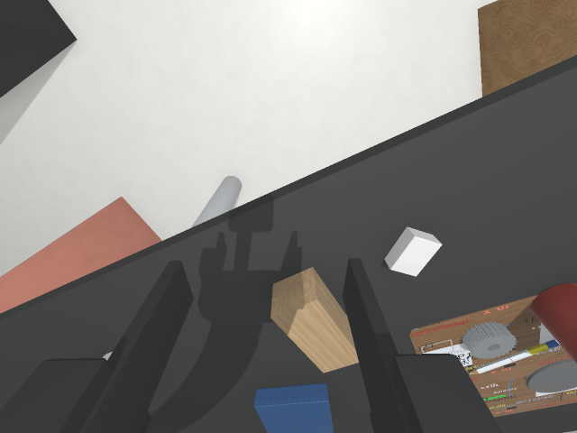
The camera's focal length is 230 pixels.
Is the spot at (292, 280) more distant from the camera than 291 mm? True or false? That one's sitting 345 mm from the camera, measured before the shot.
True
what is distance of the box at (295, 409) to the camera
501 mm
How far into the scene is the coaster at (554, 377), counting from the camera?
490 mm
